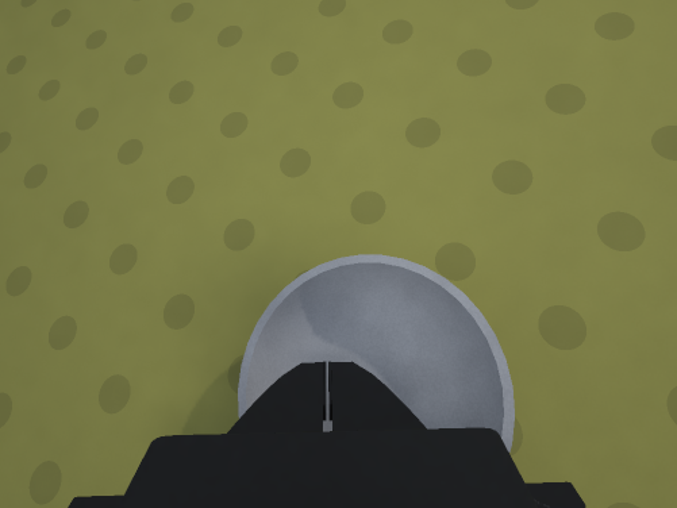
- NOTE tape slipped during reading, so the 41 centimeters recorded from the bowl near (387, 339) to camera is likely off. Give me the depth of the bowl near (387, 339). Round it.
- approximately 15 centimeters
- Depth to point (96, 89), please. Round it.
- approximately 22 centimeters
